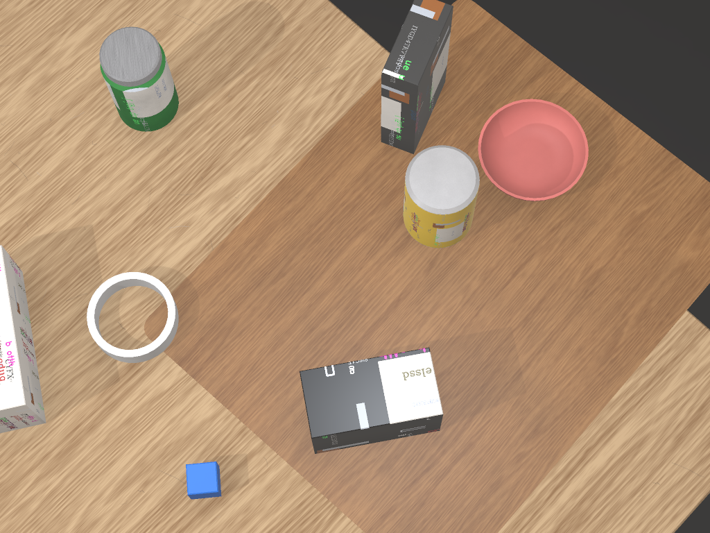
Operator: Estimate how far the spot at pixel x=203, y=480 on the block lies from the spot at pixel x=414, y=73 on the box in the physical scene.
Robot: 0.45 m
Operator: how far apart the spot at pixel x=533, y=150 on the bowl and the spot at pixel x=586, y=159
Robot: 0.06 m
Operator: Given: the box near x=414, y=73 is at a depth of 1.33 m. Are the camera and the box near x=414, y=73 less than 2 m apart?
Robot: yes
